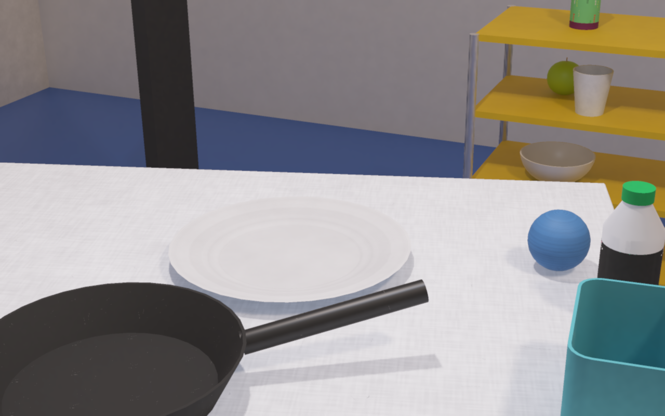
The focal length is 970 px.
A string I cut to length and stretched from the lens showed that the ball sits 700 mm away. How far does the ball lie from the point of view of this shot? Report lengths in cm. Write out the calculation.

Depth = 70.0 cm (your figure)
No estimate is needed, so the answer is 70.0 cm.
